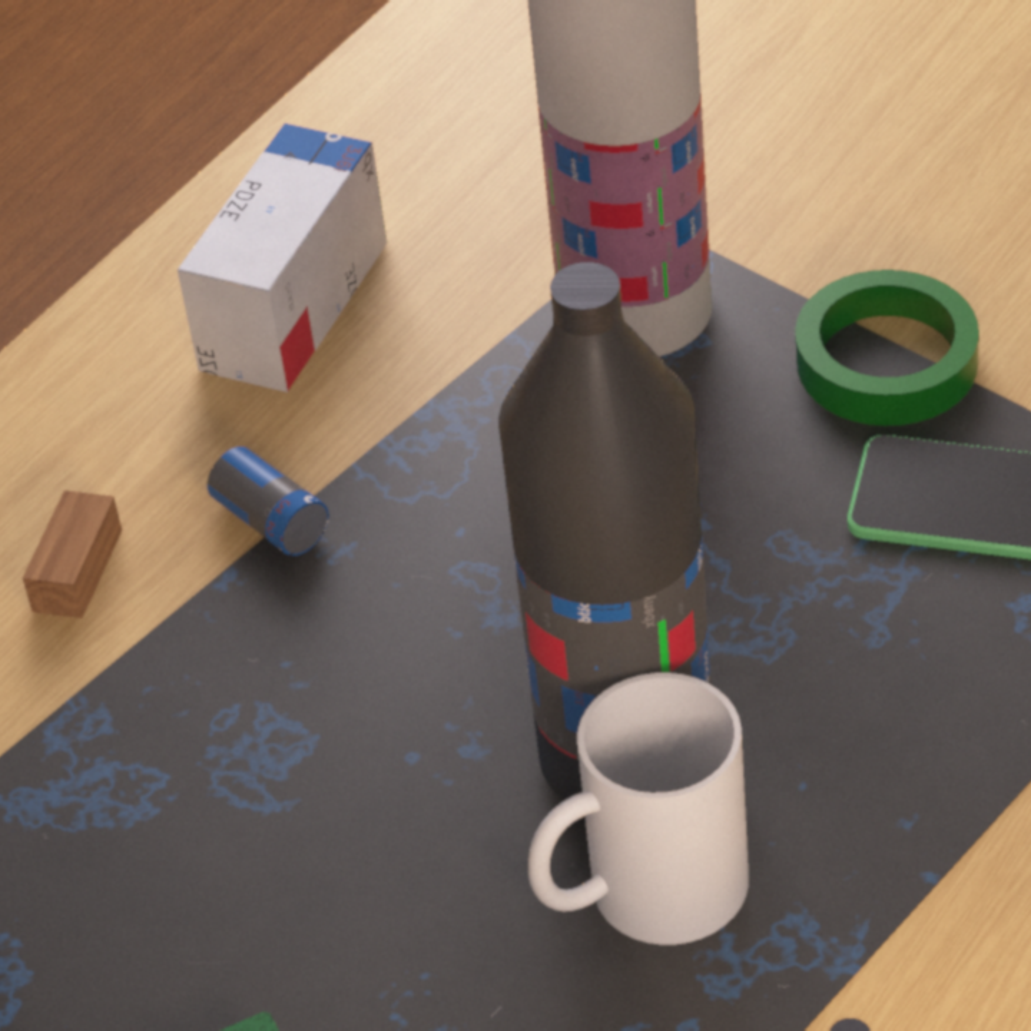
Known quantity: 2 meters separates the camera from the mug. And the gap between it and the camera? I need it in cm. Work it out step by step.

Distance ≈ 200.0 cm (your figure)
No estimate is needed, so the answer is 200.0 cm.
